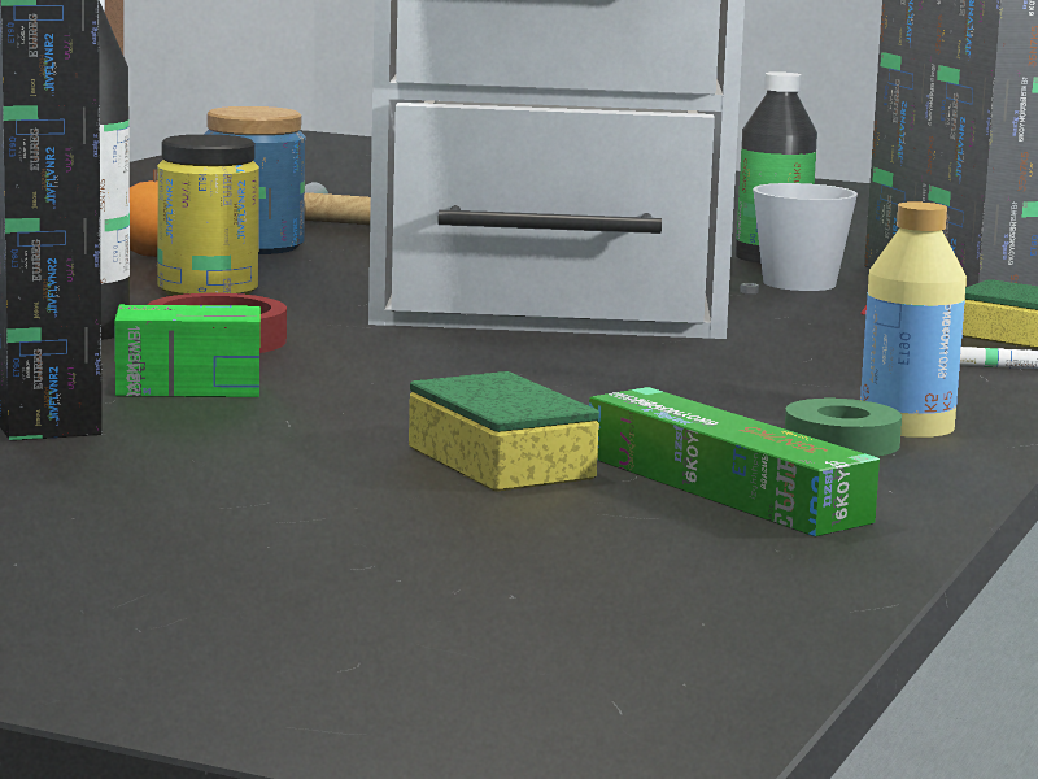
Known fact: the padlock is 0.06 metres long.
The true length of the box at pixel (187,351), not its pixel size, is 0.09 metres.
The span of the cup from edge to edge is 0.07 metres.
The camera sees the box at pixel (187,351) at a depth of 1.53 metres.
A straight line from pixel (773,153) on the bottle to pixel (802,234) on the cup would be 0.13 metres long.
